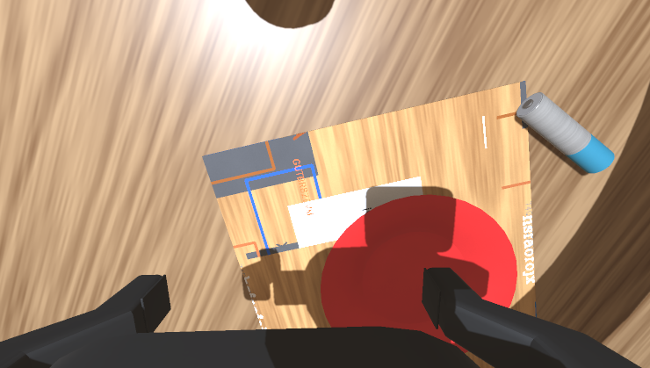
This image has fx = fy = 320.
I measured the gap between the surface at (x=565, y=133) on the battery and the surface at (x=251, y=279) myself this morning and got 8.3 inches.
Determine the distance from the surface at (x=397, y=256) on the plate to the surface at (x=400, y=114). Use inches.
~3.6 inches

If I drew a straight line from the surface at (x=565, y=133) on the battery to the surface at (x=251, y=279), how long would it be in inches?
8.3 inches

